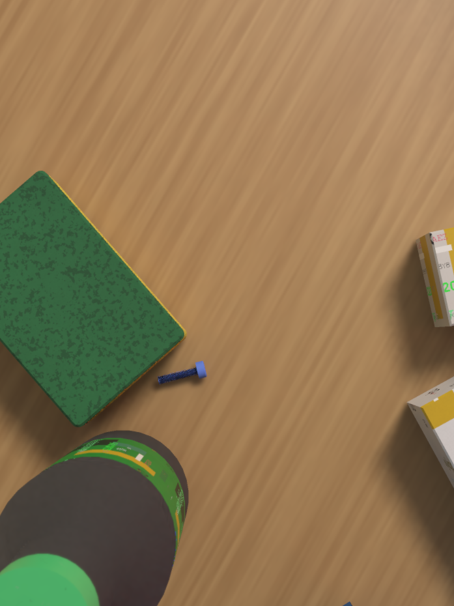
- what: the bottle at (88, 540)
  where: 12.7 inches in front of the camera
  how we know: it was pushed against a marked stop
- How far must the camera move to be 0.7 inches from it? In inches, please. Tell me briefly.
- Going by the figure you gave, it's 12 inches.
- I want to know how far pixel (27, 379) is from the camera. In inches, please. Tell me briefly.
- Depth: 20 inches.
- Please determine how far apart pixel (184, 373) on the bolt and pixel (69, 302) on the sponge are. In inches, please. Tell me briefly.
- It comes to 2.5 inches.
